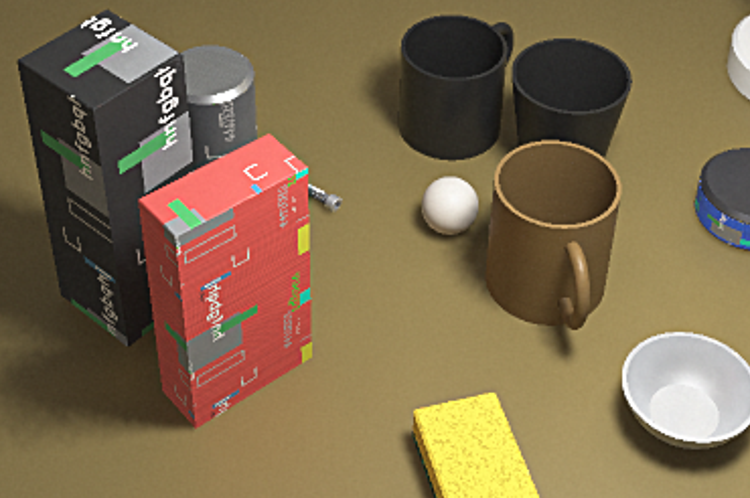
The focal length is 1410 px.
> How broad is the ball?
about 4 centimetres
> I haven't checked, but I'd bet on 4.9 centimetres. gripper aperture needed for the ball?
about 4 centimetres
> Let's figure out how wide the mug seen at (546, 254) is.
about 8.2 centimetres
